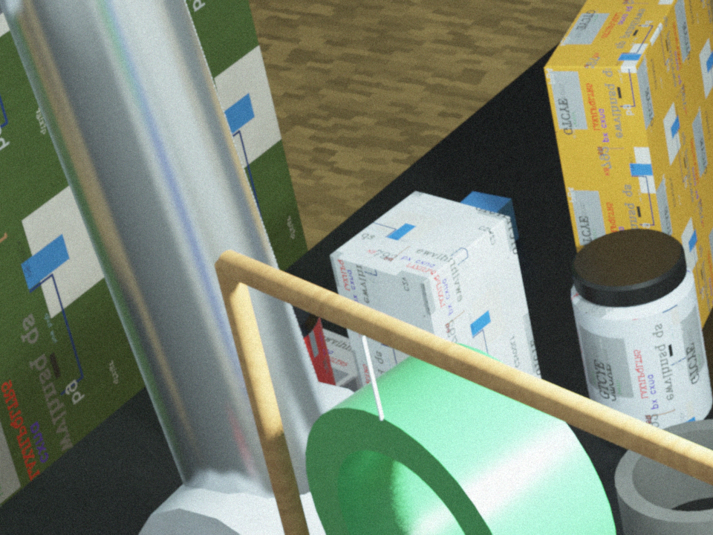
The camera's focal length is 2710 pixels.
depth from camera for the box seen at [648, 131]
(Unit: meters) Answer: 1.59 meters
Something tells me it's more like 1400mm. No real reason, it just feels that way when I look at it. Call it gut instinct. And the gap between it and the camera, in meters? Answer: 1.59 meters
